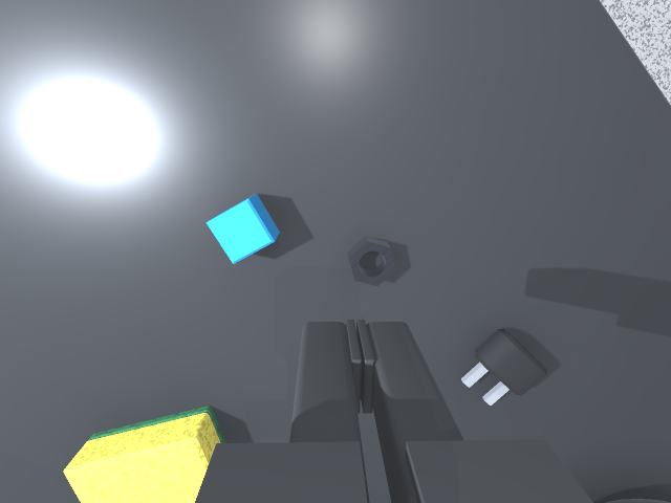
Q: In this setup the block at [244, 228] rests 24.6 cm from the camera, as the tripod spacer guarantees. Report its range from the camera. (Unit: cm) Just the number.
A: 24.6
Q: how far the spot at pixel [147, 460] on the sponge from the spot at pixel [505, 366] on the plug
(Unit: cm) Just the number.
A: 28.7
